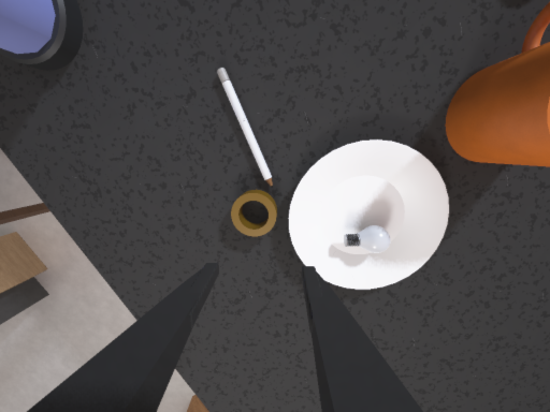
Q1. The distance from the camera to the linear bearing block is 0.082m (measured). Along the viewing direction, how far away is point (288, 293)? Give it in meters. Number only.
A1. 0.276

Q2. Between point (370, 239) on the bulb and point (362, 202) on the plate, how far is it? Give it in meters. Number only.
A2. 0.042

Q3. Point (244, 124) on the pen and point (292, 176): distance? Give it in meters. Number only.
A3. 0.073

